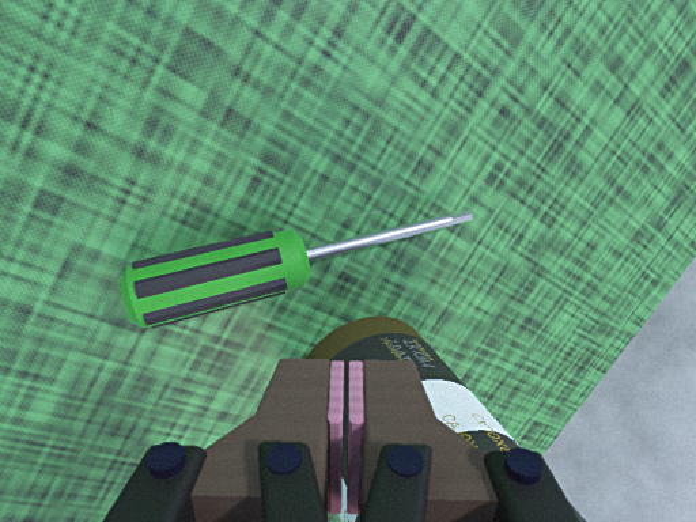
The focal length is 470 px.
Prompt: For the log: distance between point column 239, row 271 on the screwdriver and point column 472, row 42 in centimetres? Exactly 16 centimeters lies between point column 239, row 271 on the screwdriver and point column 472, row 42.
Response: 16 centimeters

